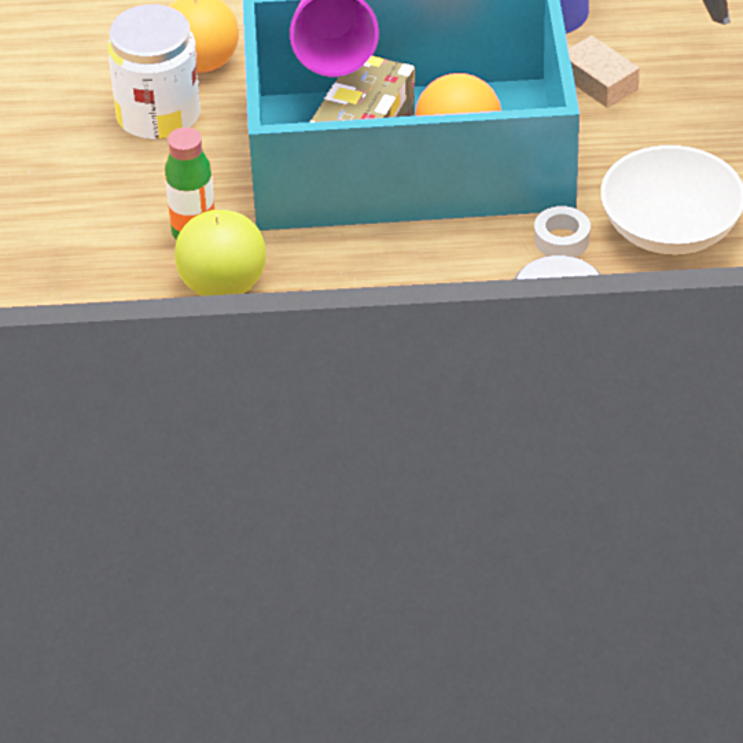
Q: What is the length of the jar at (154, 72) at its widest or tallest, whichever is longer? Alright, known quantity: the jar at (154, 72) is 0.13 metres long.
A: According to the information above, 0.13 metres.
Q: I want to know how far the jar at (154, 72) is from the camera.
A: That's 2.67 metres.
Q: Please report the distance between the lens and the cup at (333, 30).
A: The camera is 2.71 metres from the cup at (333, 30).
